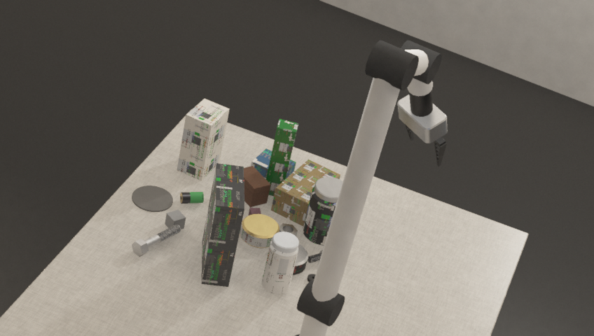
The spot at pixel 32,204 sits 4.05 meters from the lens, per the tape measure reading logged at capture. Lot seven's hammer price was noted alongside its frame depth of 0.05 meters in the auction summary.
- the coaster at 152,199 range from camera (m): 2.87
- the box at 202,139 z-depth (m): 2.9
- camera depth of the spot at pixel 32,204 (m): 4.05
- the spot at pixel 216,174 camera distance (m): 2.63
